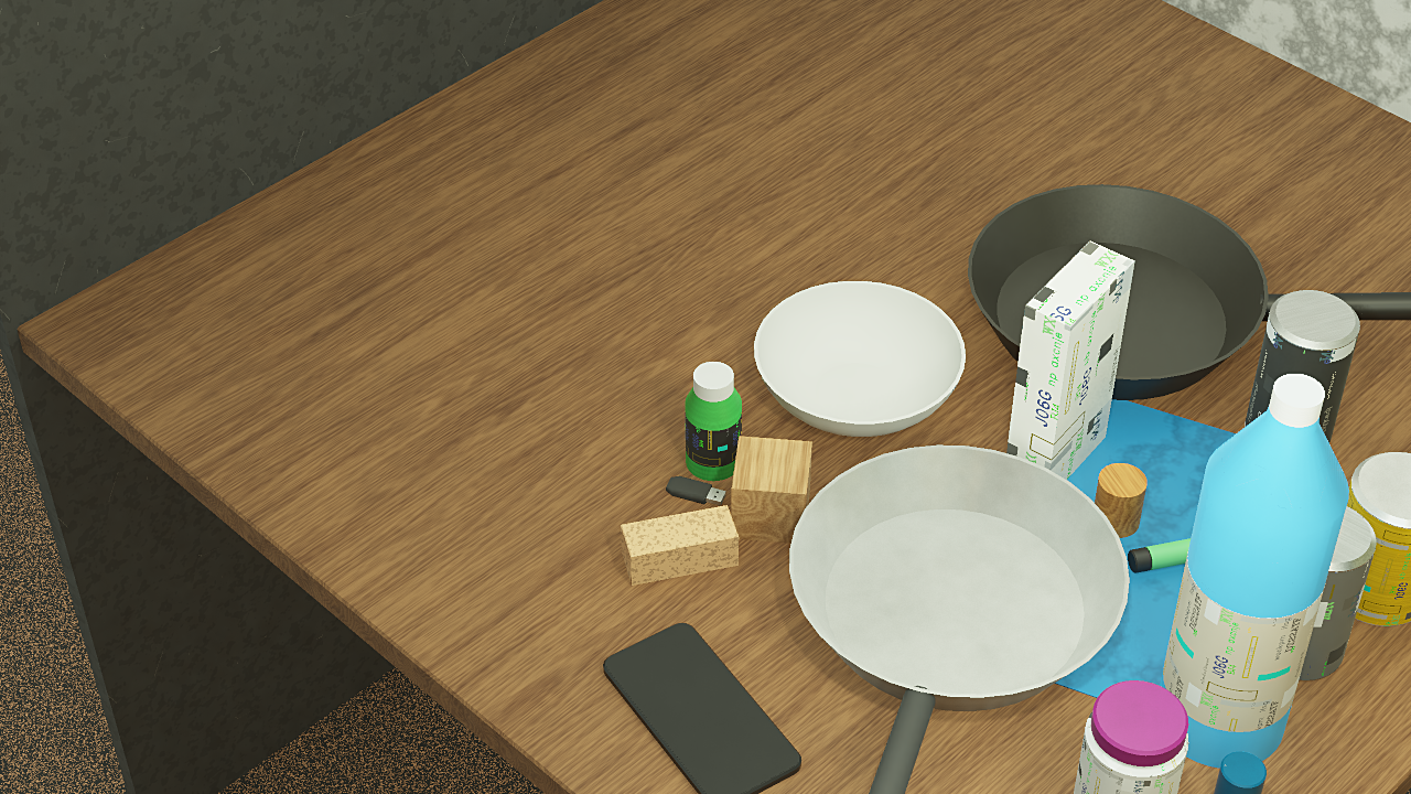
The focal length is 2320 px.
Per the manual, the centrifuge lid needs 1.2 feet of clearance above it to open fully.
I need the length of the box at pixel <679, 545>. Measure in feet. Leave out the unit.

0.3

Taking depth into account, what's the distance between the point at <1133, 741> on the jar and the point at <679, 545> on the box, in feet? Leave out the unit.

1.3

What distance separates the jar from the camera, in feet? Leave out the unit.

4.6

